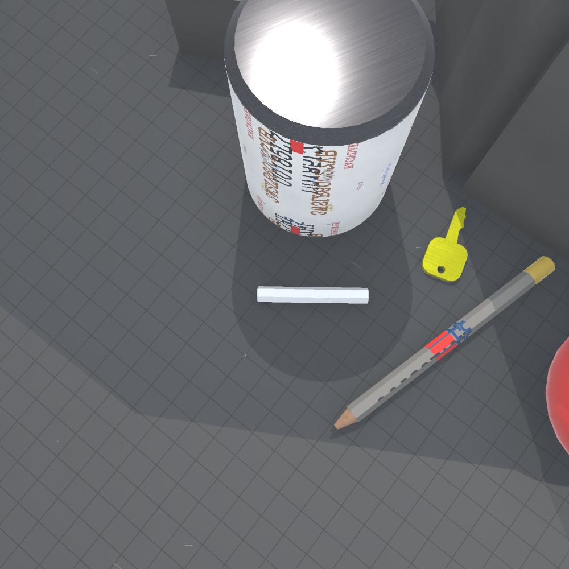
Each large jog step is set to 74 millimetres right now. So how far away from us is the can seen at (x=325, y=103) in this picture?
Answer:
197 millimetres
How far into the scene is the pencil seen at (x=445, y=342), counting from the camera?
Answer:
280 millimetres
